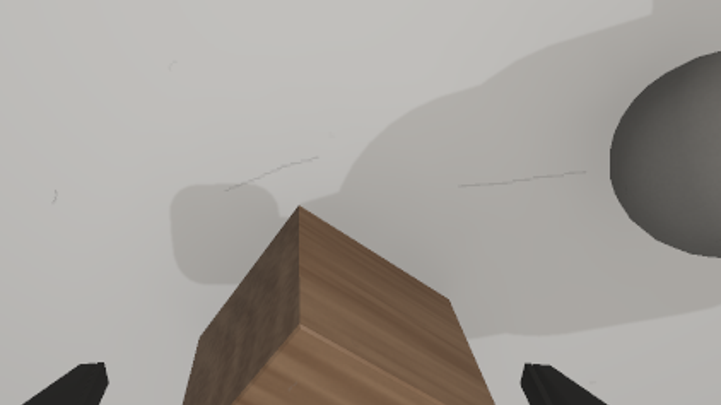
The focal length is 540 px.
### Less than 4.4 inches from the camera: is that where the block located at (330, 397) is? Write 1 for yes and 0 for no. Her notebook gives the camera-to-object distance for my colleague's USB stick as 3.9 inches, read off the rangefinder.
1

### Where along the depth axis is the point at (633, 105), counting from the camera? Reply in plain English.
Depth: 4.6 inches.

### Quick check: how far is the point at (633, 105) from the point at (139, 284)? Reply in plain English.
About 4.7 inches apart.

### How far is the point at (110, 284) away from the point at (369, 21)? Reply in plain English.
My estimate is 3.6 inches.

